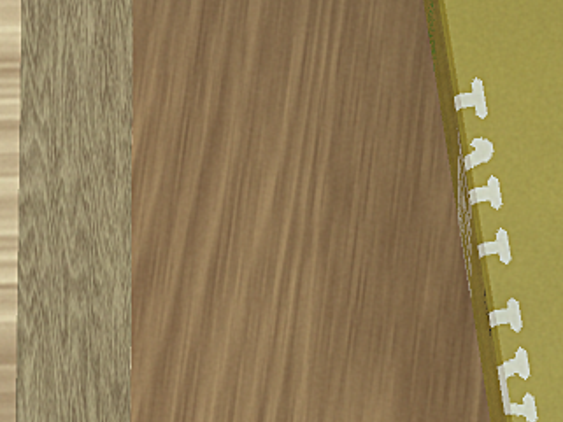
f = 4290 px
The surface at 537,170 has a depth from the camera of 572 millimetres.
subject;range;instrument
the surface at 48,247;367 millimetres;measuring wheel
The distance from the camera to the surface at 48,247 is 367 millimetres.
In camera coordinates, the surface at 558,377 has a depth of 606 millimetres.
